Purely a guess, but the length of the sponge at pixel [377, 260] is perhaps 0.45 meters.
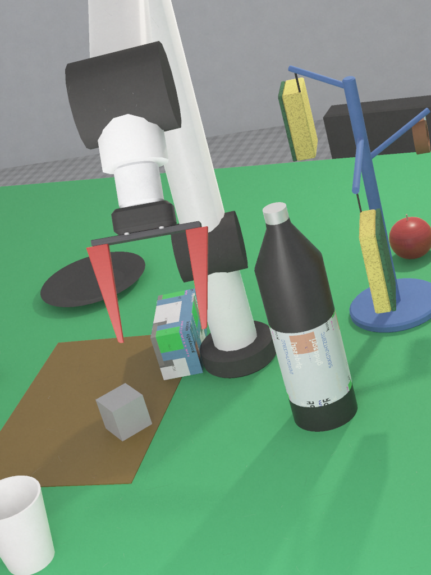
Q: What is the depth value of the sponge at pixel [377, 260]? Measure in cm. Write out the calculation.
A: Actual size ≈ 13.2 cm
Endpoints: (367, 210), (388, 312)
Apparent size = √((388 − 367)² + (312 − 210)²) = 104 px
Focal length ≈ 1200 px
Distance = focal length × actual size ÷ apparent size = 1200 × 13.2 ÷ 104 = 152.3 cm
